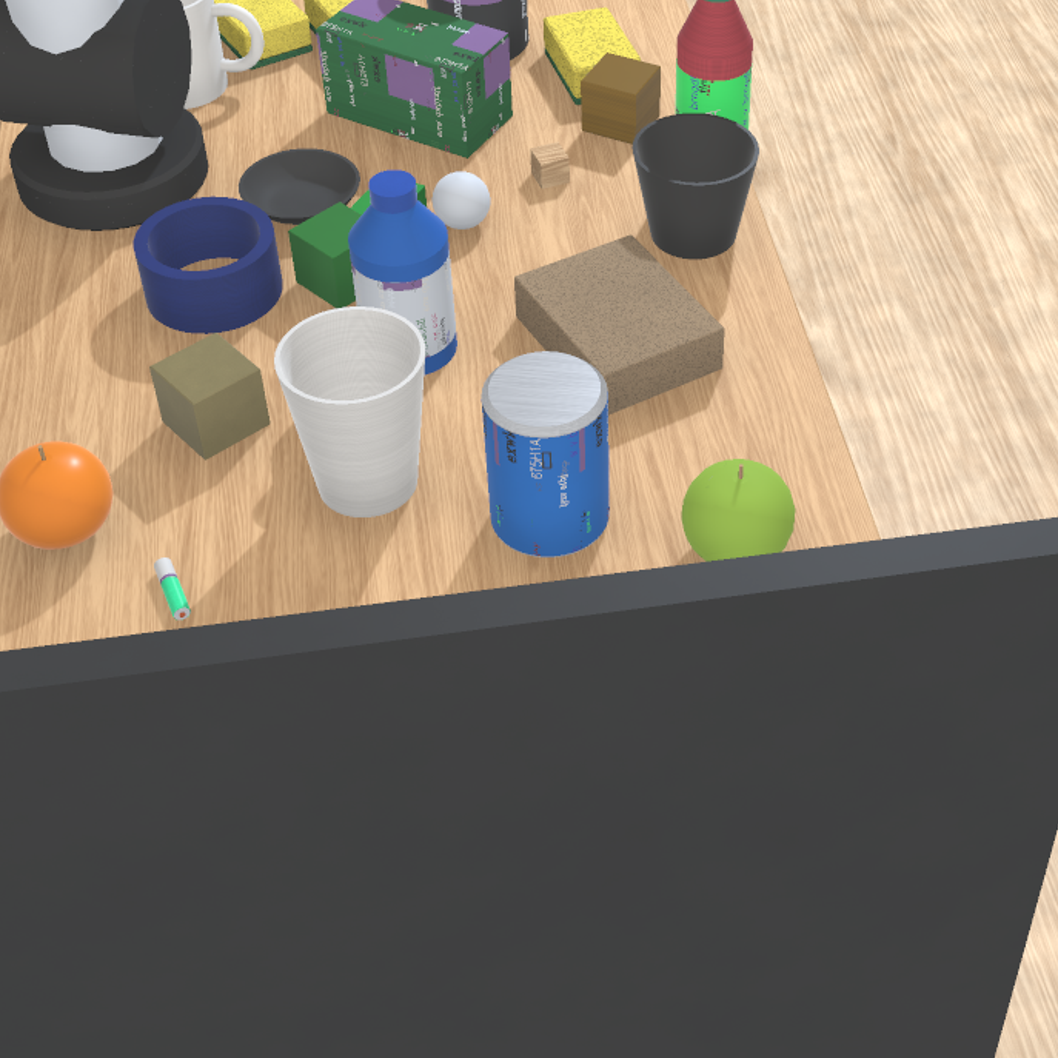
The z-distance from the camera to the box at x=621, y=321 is 1.208 metres.
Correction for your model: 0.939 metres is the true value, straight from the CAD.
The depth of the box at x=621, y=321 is 0.939 metres.
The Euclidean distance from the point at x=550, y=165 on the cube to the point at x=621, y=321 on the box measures 0.167 metres.
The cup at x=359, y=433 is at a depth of 0.82 metres.
